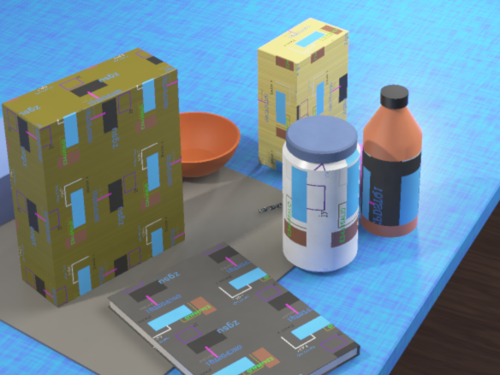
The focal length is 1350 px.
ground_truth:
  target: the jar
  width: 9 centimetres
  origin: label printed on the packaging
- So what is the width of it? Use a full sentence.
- The jar measures 9 centimetres across.
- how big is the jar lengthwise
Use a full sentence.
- The span of the jar along its longest direction is 19 centimetres.
